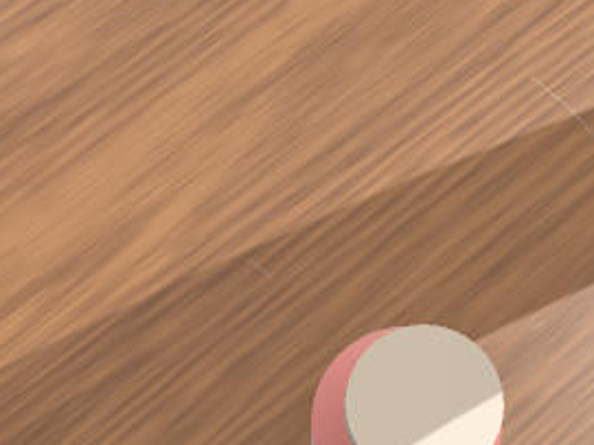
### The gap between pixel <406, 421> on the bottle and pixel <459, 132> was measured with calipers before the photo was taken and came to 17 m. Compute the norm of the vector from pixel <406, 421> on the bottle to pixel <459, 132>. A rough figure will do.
It looks closer to 17 cm, so I'd double-check that 17 m.

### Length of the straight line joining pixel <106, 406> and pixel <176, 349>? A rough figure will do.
They're about 3 cm apart.

